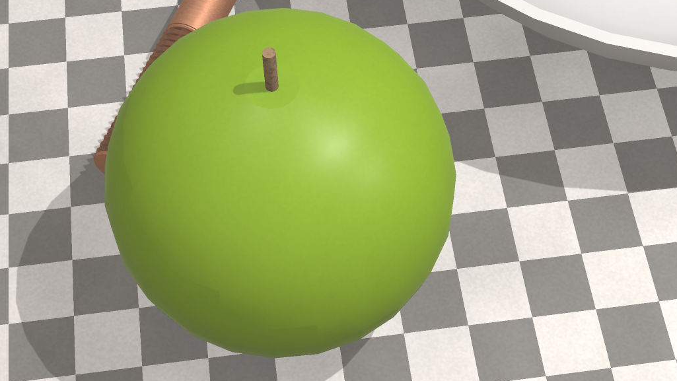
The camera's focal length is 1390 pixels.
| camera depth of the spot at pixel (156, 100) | 0.266 m |
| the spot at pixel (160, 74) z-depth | 0.271 m |
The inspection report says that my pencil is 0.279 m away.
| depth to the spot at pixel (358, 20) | 0.354 m |
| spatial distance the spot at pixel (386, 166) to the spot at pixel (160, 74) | 0.049 m |
